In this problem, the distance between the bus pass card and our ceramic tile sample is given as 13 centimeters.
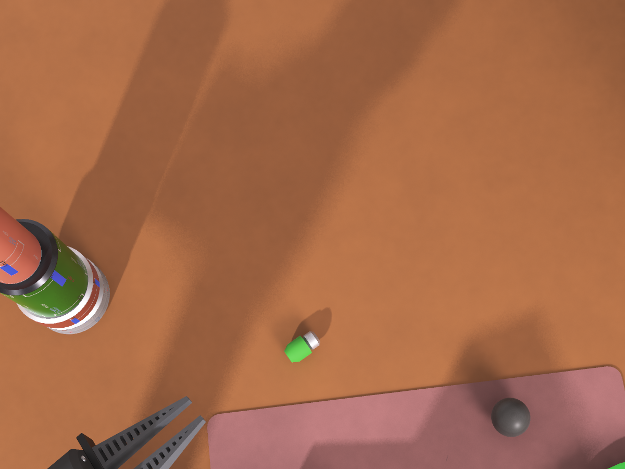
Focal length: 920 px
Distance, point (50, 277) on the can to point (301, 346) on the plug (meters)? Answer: 0.275
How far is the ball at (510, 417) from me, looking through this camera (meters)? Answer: 0.93
